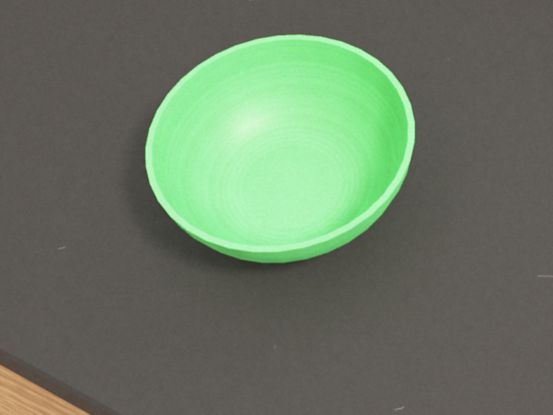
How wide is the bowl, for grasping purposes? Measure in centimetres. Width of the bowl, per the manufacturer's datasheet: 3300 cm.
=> It looks closer to 13.1 cm, so I'd double-check that 3300 cm.
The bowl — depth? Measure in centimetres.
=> 53.2 cm
